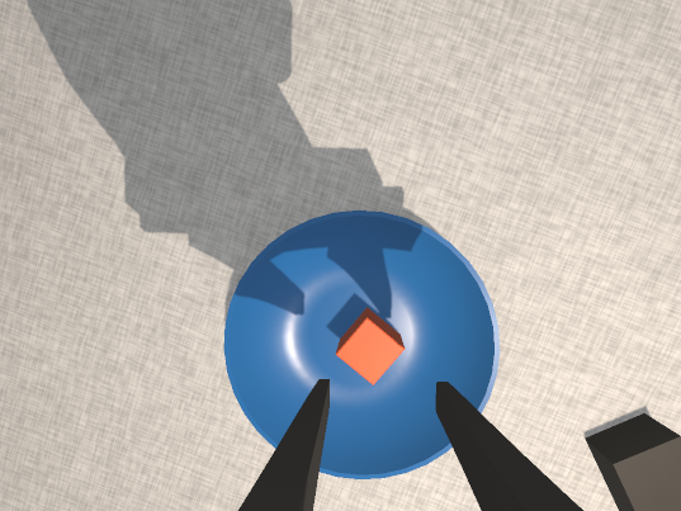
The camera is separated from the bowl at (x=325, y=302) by 21.2 cm.
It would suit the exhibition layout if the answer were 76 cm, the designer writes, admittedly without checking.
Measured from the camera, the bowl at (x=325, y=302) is 21.2 cm away.
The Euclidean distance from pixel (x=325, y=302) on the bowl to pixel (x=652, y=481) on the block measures 23.1 cm.
